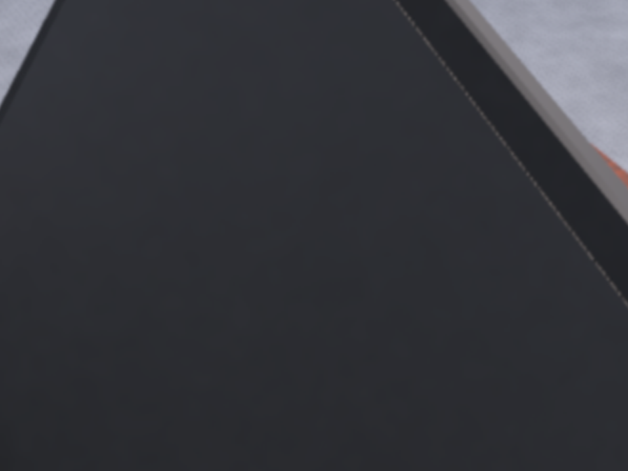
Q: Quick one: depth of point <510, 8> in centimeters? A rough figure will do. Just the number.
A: 205
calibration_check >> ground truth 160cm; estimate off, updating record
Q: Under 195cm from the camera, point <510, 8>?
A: Yes.
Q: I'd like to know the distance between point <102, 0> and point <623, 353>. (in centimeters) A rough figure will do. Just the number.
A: 20
